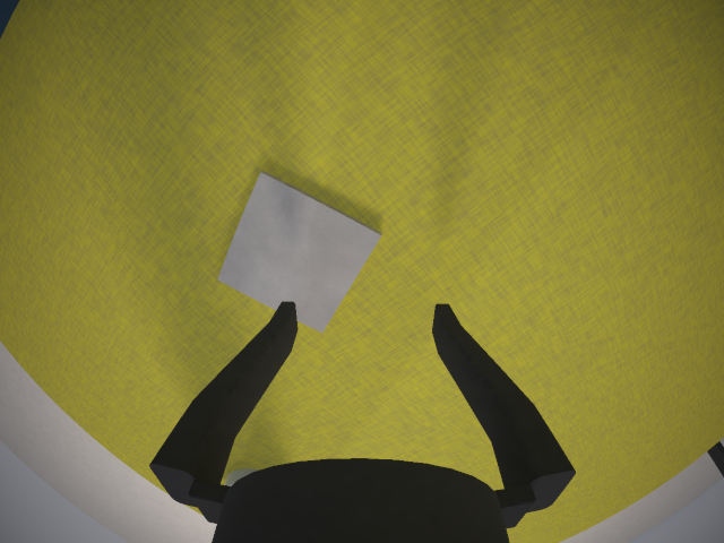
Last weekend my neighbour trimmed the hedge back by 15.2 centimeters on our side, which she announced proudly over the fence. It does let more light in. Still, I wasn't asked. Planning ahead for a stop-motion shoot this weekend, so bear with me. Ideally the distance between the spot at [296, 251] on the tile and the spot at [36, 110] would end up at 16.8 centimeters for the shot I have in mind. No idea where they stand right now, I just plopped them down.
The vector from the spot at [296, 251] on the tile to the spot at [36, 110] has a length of 22.1 centimeters.
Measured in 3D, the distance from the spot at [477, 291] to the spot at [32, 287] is 35.9 centimeters.
